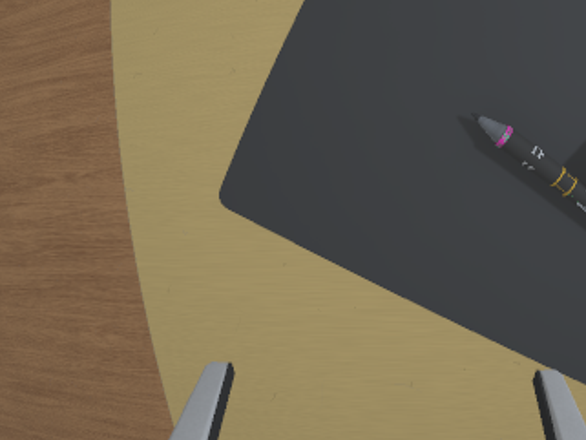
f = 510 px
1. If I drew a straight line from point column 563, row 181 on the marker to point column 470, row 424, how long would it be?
approx. 18.4 cm
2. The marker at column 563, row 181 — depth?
approx. 25.9 cm
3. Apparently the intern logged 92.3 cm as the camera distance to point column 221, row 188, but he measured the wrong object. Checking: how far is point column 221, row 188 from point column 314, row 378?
approx. 14.4 cm
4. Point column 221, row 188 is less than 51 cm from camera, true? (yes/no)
yes
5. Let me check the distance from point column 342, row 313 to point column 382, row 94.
approx. 14.1 cm
